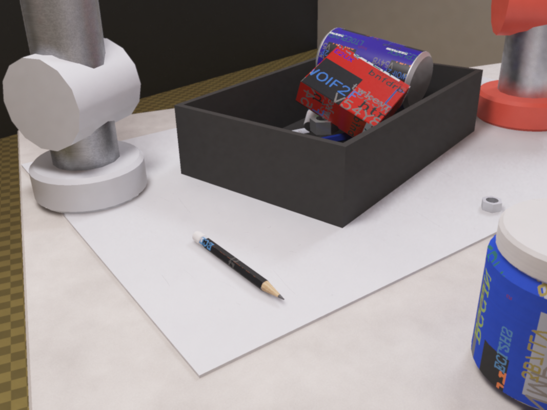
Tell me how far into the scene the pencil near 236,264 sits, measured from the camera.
0.44 m
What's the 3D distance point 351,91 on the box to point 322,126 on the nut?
0.044 m
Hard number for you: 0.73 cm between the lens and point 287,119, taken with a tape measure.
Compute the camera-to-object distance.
About 0.729 m, going by the photo. Is 0.73 cm a typo?
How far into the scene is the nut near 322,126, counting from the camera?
0.578 m
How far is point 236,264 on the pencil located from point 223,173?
0.153 m
